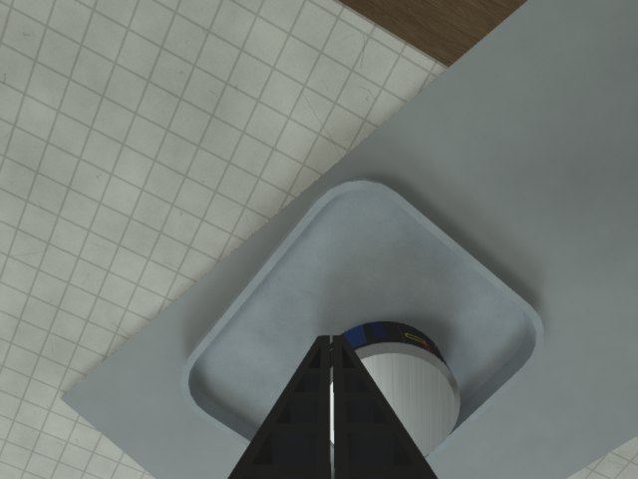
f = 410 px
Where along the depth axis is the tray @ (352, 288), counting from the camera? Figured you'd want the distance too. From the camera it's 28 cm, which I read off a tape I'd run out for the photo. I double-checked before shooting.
28 cm
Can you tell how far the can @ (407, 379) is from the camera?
25.5 cm
